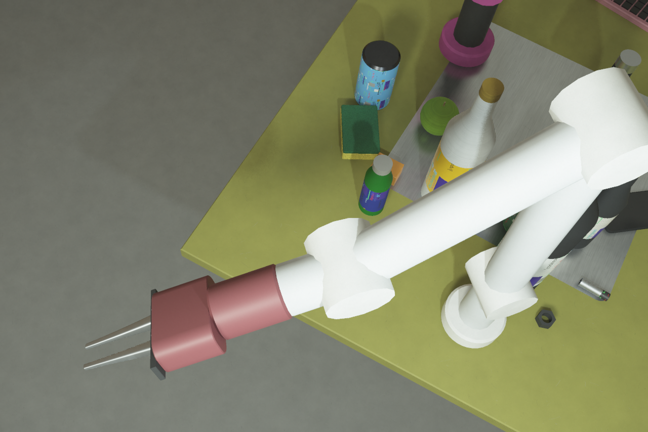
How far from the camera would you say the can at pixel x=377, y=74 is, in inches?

Around 46 inches

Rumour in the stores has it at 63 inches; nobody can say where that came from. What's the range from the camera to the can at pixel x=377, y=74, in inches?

Around 46 inches

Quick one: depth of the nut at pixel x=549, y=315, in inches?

Around 44 inches

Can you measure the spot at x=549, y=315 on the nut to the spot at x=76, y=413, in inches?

Around 52 inches

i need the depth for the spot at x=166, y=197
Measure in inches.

Around 86 inches

